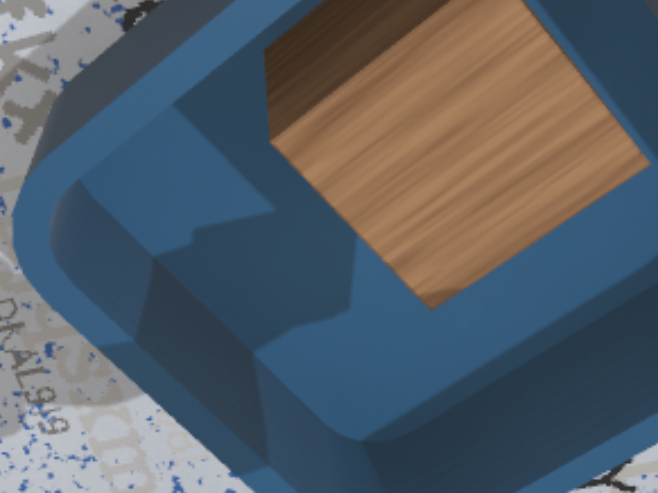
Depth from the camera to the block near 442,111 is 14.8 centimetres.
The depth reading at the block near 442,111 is 14.8 centimetres.
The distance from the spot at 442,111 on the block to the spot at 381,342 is 7.4 centimetres.
